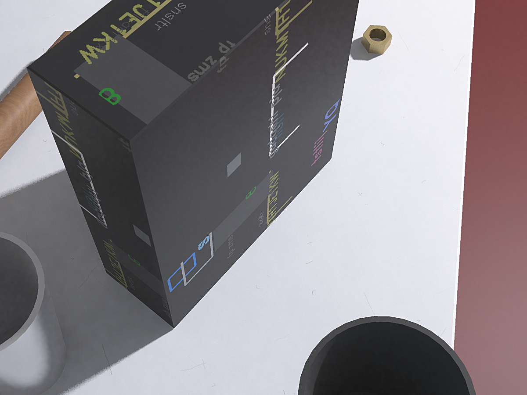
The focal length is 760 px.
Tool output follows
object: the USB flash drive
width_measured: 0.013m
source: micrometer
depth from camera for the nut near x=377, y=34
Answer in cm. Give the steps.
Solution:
Physical size ≈ 2.1 cm
Edge pixels: (362, 38), (391, 40)
Apparent size = √((391 - 362)² + (40 - 38)²) = 29 px
Distance = focal length · physical size / apparent size = 760 · 2.1 / 29 = 55.0 cm
